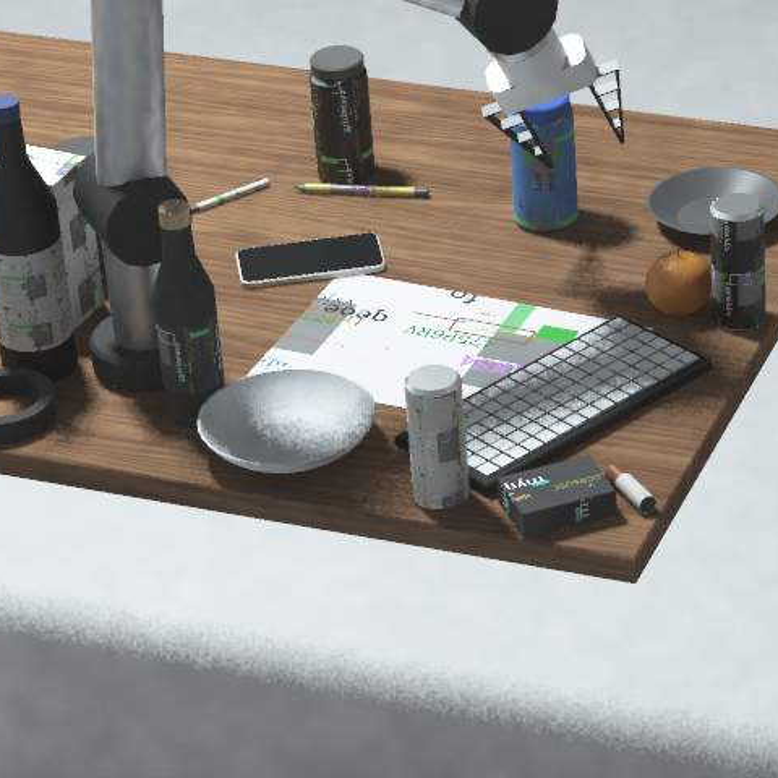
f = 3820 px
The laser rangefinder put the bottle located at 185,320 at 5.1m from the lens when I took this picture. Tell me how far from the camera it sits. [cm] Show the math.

Depth ~ 510.0 cm, as given
No estimate is needed, so the answer is 510.0 cm.
